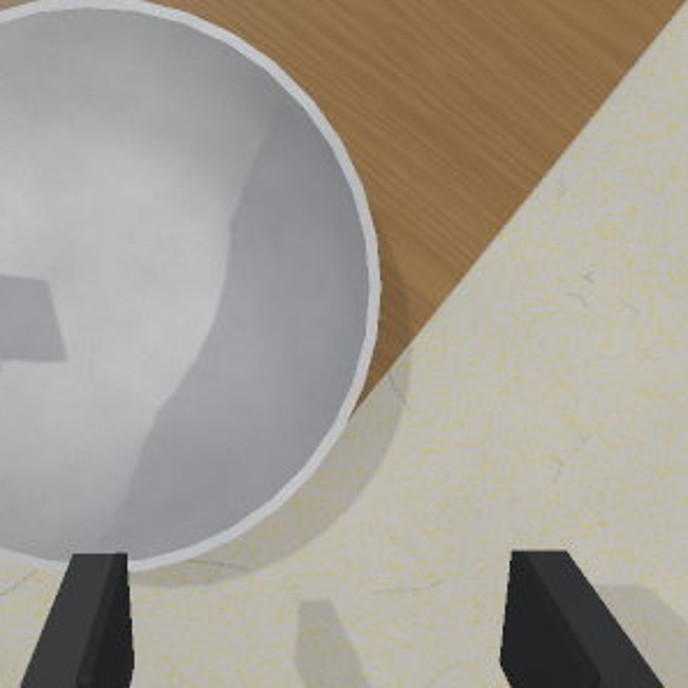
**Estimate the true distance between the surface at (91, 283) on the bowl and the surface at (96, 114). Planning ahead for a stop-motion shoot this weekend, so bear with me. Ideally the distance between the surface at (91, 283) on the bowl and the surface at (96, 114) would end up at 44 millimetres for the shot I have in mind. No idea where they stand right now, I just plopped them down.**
53 millimetres.

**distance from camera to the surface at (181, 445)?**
214 millimetres.

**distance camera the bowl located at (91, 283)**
216 millimetres.

